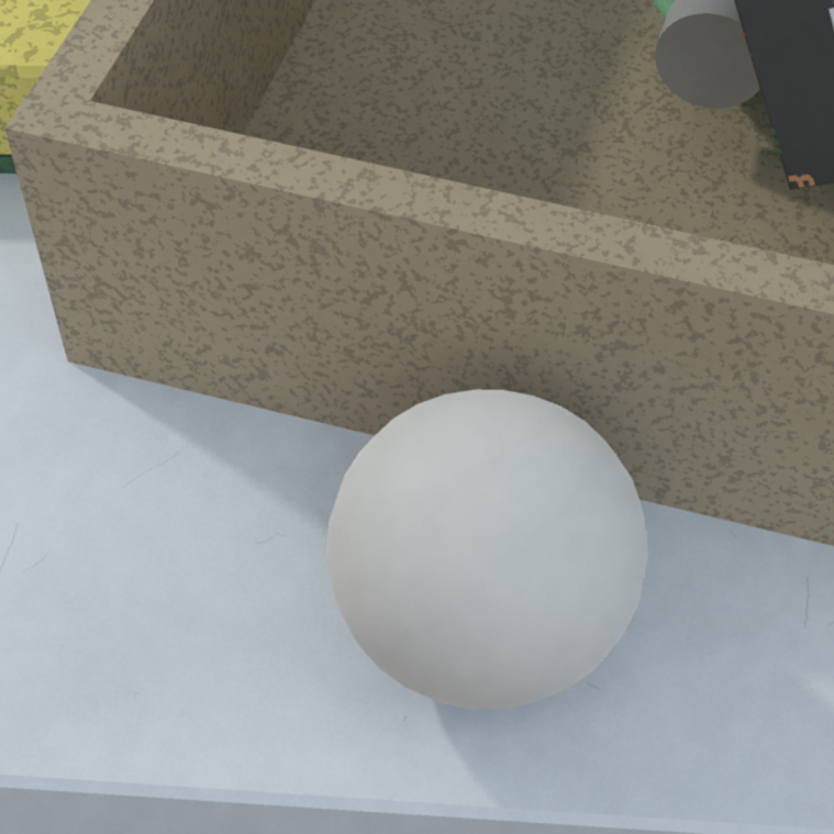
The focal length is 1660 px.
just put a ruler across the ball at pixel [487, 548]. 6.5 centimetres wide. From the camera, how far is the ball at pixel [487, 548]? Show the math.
Physical span ≈ 6.5 cm (given)
Edges: (327, 549), (647, 549)
Span in the image = 647 - 327 = 320 px
Depth = focal length · physical span / span in the image = 1660 · 6.5 / 320 = 33.7 cm
